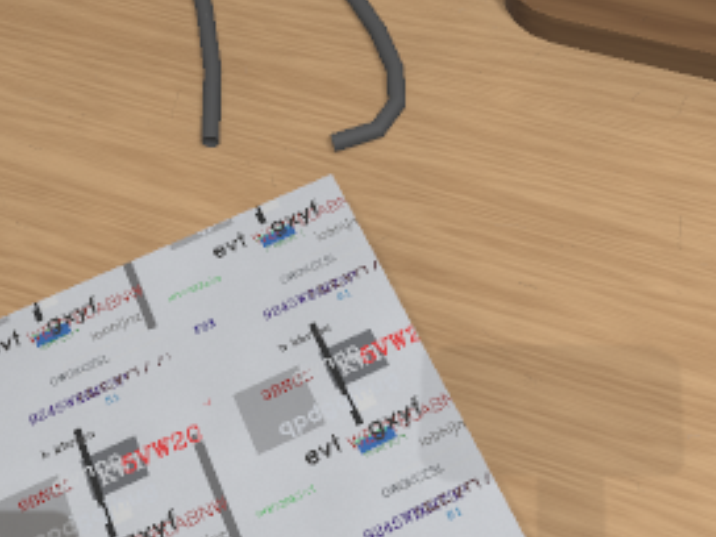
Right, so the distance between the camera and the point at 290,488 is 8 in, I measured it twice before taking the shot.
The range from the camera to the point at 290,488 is 8 in.
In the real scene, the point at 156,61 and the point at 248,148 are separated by 1.5 in, point to point.
